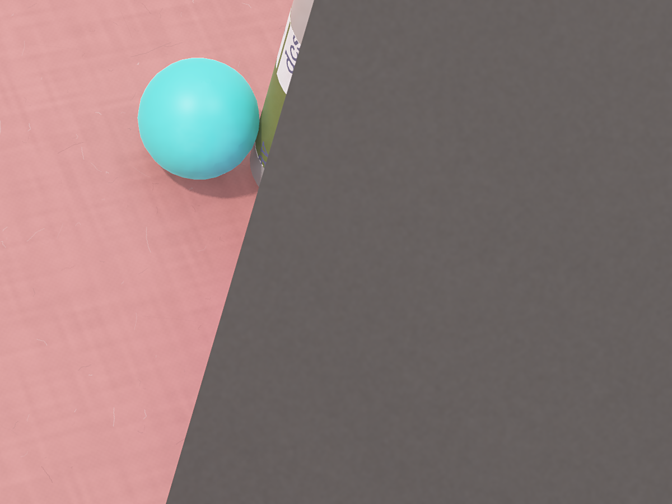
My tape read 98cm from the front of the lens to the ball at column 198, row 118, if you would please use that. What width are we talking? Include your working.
Distance from the camera ≈ 98.0 cm (from the question)
Edges: (138, 108), (258, 128)
Apparent size = √((258 − 138)² + (128 − 108)²) = 122 px
Focal length ≈ 2130 px
True size = distance from the camera × apparent size ÷ focal length = 98.0 × 122 ÷ 2130 = 5.6 cm
